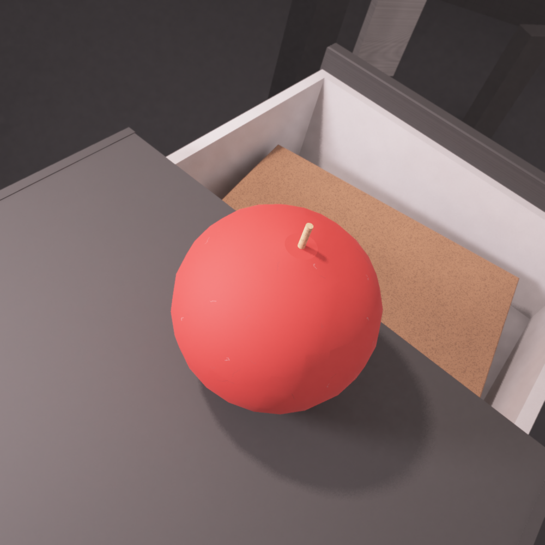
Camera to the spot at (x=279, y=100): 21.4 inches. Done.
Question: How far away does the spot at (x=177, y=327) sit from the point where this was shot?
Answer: 10.2 inches

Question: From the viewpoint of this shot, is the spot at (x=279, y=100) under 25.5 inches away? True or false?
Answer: true

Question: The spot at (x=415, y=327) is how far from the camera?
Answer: 18.5 inches

